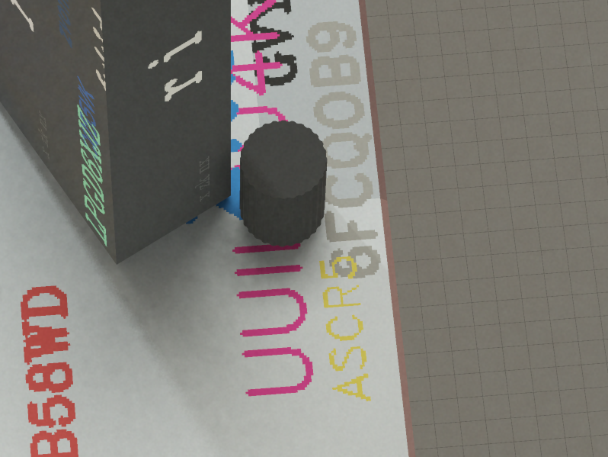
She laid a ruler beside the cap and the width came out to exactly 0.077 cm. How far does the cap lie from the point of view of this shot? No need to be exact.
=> around 106 cm
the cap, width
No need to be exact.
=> It looks closer to 2 cm, so I'd double-check that 0.077 cm.
